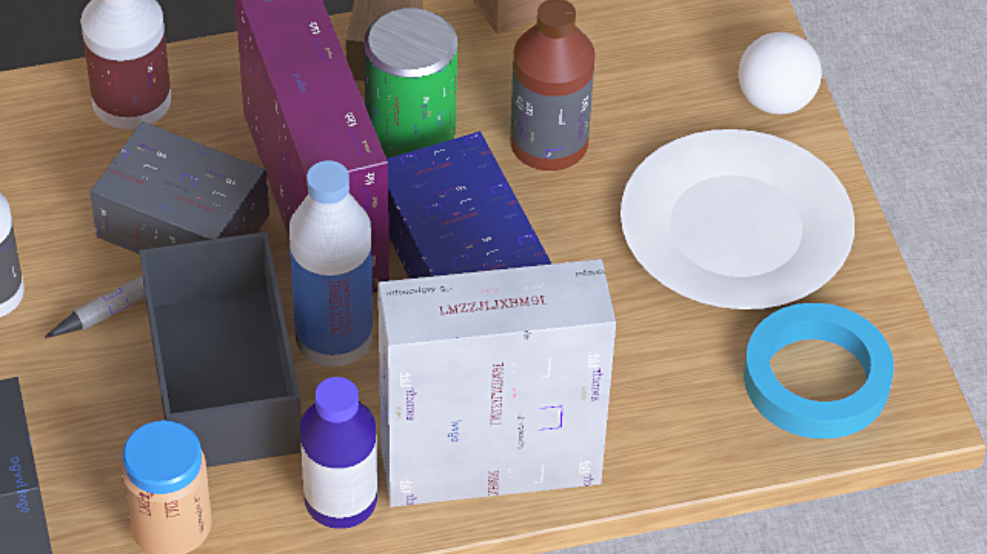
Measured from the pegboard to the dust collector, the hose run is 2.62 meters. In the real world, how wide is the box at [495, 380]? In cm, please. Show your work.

Depth: about 191.8 cm
Edge pixels: (380, 394), (610, 371)
Size in pixels = sqrt((610 - 380)^2 + (394 - 371)^2) = 231 px
Focal length: about 2760 px
Real size = depth * size in pixels / focal length = 191.8 * 231 / 2760 = 16.1 cm
